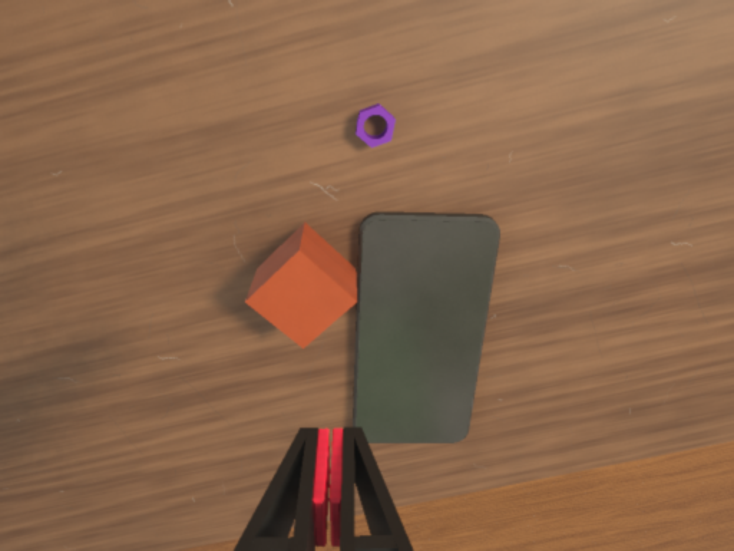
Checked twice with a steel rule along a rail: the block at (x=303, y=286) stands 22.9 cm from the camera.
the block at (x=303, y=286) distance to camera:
22.9 cm
